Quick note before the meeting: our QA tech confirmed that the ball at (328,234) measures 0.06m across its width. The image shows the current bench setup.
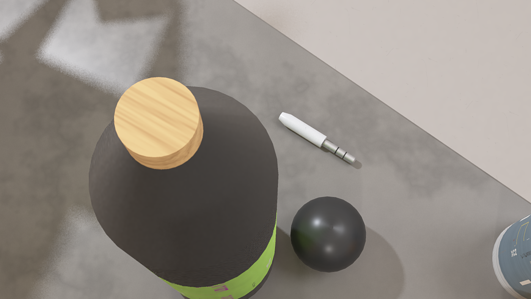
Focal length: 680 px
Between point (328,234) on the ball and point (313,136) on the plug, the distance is 0.11m.
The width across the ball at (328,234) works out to 0.06m.
